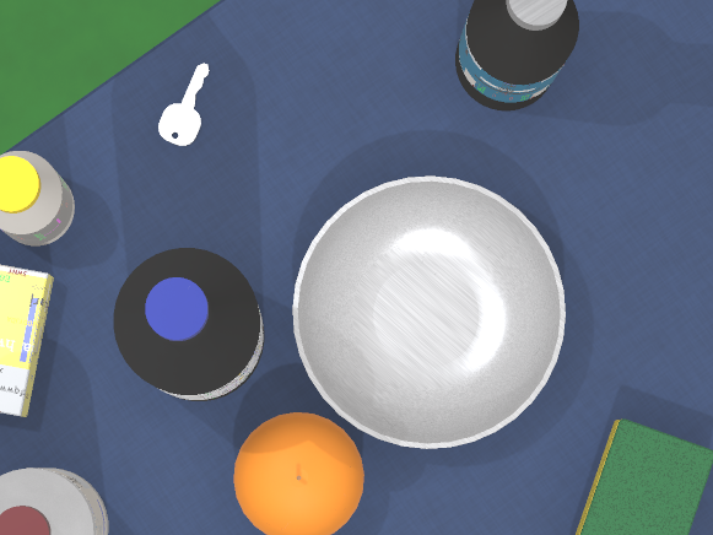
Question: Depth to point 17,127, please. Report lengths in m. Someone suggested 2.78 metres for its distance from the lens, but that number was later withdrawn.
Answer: Measured from the camera, point 17,127 is 2.52 metres away.

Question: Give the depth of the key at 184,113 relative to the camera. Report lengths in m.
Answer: Measured from the camera, the key at 184,113 is 1.66 metres away.

